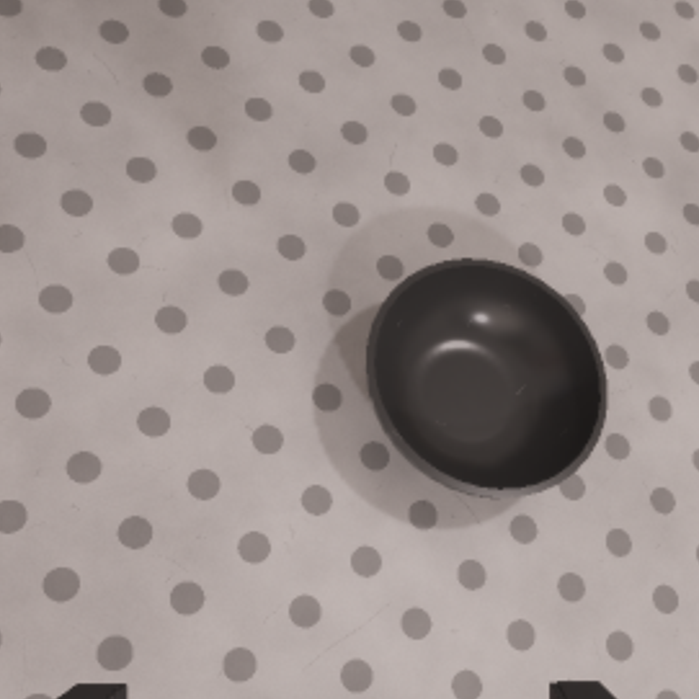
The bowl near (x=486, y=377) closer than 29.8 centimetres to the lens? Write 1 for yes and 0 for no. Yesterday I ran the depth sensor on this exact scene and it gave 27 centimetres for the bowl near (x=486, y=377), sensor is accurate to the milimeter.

1

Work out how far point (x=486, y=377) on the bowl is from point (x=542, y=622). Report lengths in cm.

7.9 centimetres

